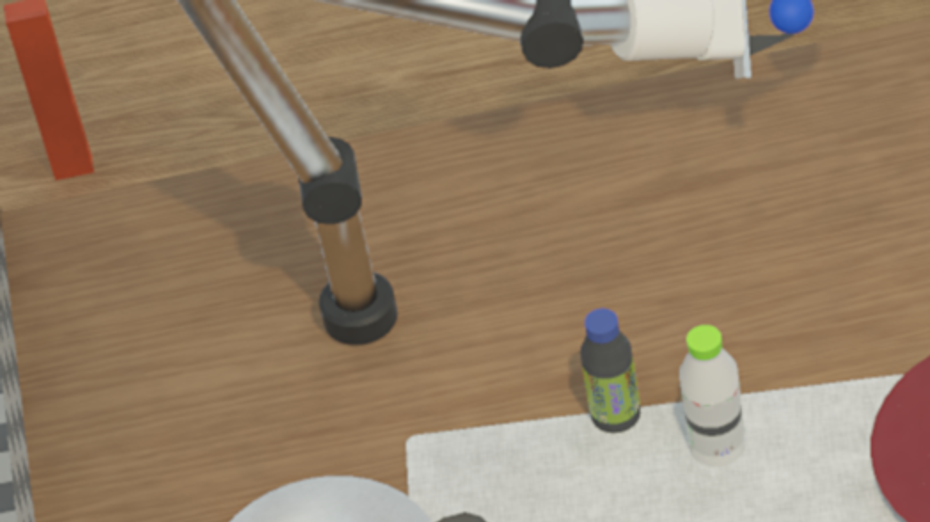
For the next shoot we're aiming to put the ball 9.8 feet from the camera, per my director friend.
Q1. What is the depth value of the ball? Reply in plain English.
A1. The depth is 11 feet.

